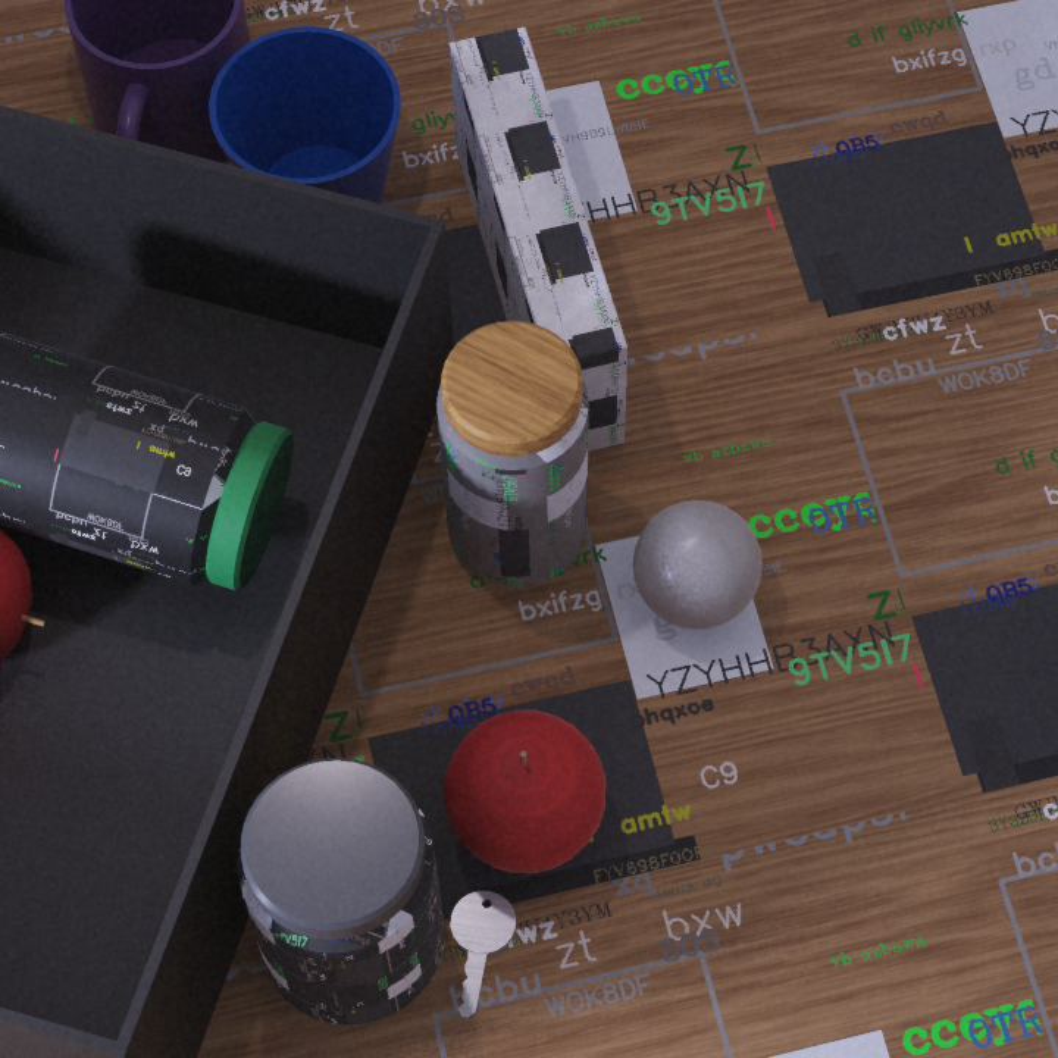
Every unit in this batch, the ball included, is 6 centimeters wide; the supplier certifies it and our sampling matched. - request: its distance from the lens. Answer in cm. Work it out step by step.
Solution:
Actual size = 6.0 cm (from the question)
Edges: (634, 564), (761, 564)
Apparent size = 761 - 634 = 127 px
Focal length ≈ 2840 px
Depth = focal length * actual size / apparent size = 2840 * 6.0 / 127 = 134.2 cm
